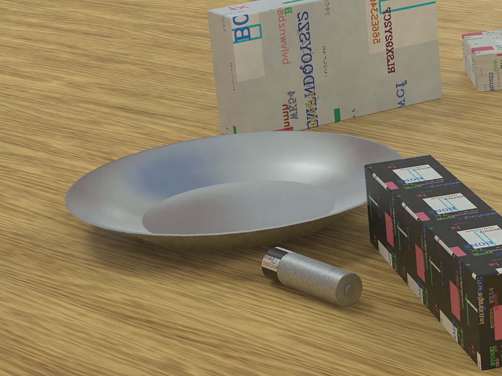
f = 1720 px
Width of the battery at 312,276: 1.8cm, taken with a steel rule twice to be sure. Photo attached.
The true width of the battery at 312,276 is 1.8cm.
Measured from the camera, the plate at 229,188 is 110.7cm away.
